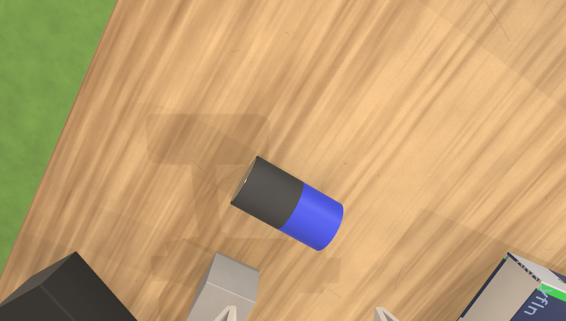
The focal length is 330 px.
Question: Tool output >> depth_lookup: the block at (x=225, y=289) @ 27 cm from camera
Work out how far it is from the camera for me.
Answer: 27 cm

